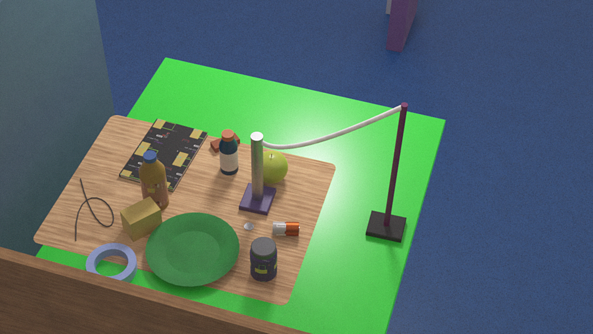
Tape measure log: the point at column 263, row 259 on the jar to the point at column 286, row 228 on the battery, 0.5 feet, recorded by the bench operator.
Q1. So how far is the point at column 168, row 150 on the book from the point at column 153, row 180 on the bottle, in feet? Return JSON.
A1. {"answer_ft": 0.7}

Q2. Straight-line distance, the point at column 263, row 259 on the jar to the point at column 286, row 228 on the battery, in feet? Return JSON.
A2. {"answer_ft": 0.5}

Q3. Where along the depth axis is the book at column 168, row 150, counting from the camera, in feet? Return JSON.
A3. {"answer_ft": 7.3}

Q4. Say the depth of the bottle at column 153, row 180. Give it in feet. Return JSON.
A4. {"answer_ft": 6.6}

